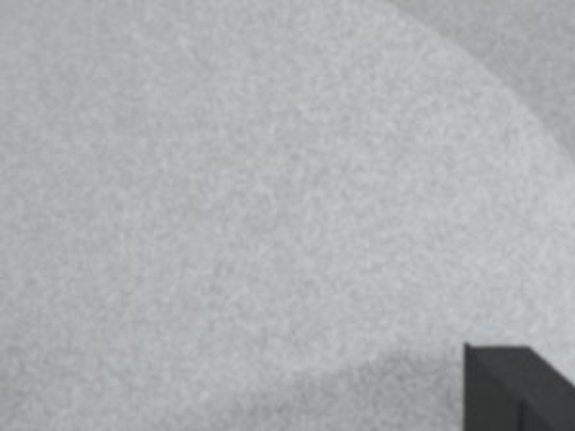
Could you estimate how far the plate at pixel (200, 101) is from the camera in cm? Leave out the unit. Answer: 14.6
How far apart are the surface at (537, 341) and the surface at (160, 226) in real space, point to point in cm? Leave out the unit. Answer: 6.3
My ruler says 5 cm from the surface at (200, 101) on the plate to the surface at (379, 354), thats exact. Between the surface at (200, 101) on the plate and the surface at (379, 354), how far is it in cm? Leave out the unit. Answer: 5
